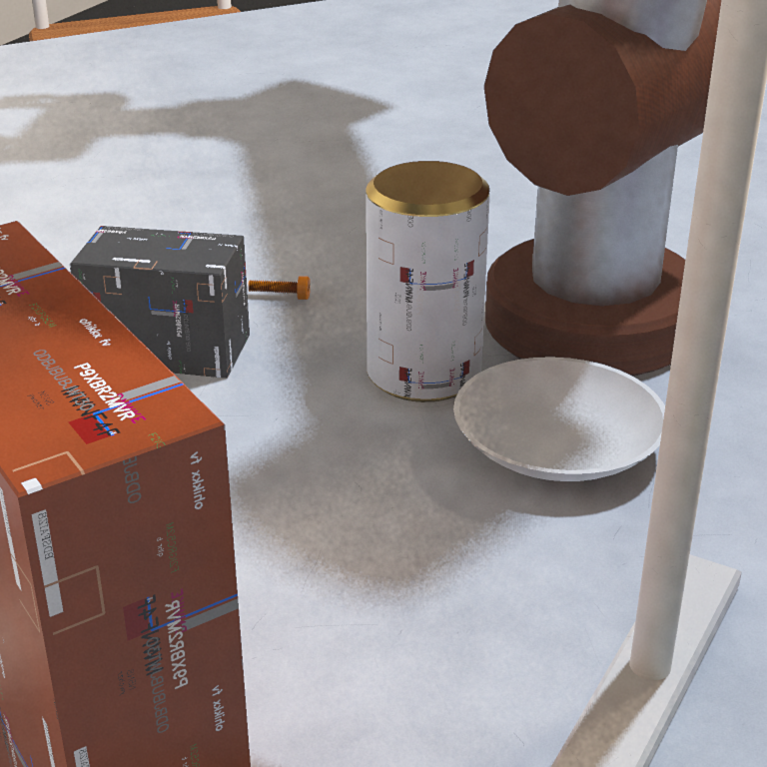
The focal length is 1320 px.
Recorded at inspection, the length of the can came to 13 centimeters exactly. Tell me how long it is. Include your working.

True size = 13.0 cm (as stated)
Answer: 13.0 cm
